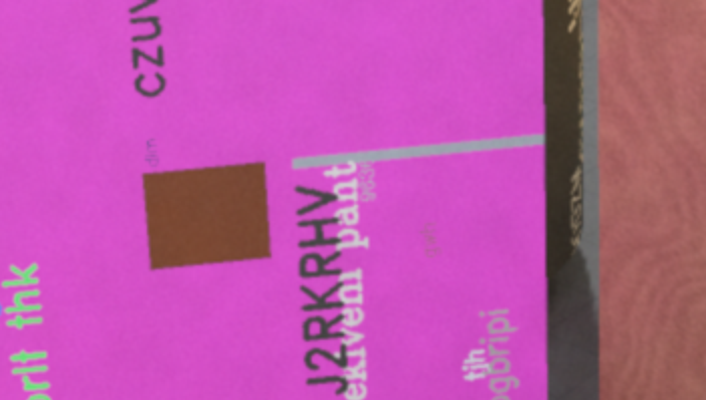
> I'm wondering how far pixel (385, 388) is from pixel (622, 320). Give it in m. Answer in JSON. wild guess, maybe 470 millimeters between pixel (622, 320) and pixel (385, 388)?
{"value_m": 0.086}
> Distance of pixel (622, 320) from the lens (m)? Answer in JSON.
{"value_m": 0.372}
